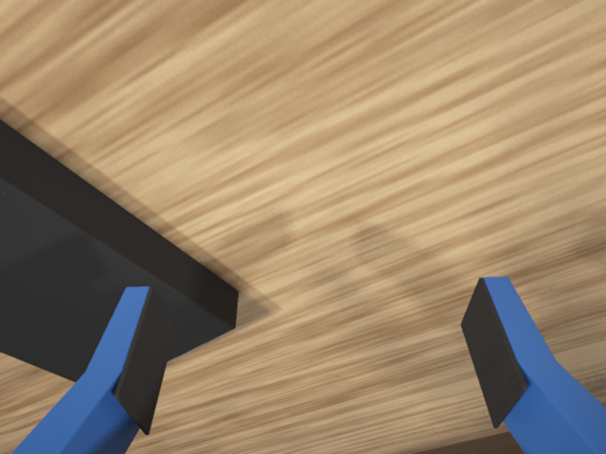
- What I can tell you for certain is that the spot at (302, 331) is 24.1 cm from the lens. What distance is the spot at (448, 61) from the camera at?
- Approximately 13.7 cm
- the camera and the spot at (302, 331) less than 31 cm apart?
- Yep
